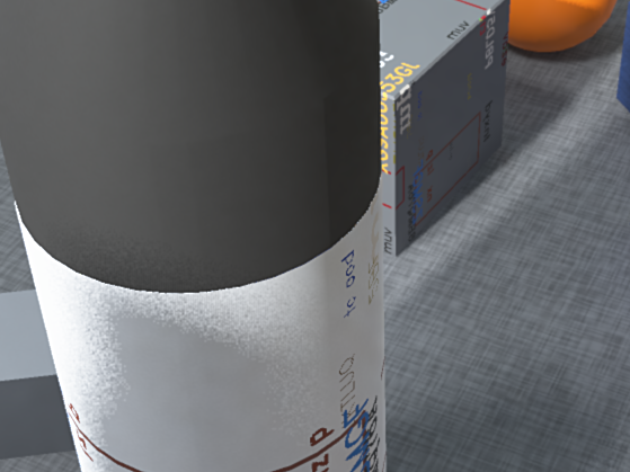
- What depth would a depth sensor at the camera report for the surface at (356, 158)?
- 25.9 cm
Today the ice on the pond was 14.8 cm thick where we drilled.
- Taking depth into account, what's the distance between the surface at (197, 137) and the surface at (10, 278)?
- 26.5 cm
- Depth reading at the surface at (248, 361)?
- 27.1 cm
